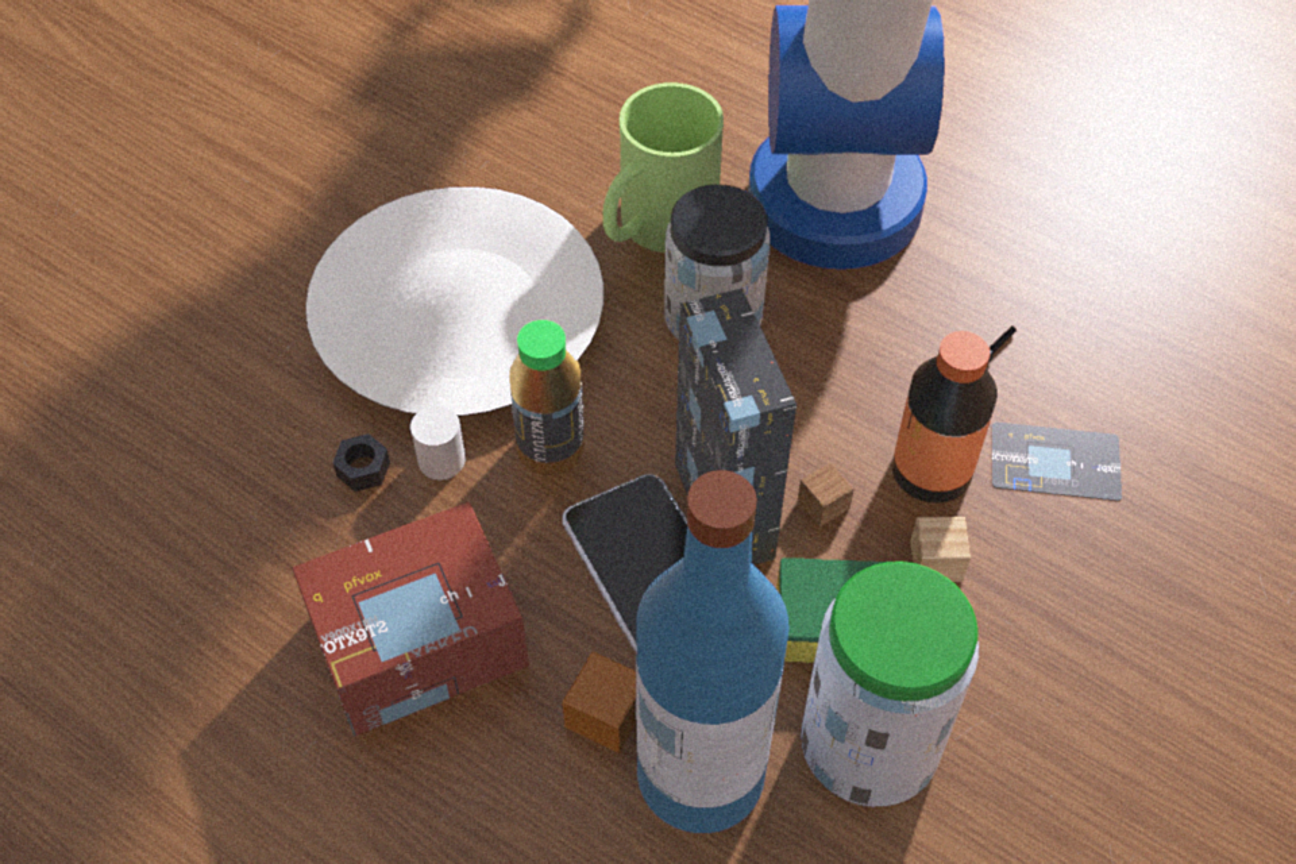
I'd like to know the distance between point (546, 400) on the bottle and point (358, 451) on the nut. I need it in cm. 15.2
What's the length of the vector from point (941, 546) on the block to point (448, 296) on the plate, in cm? 40.1
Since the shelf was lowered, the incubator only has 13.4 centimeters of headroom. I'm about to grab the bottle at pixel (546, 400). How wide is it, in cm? 4.4
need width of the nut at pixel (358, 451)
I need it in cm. 3.5
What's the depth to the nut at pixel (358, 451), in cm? 104.9
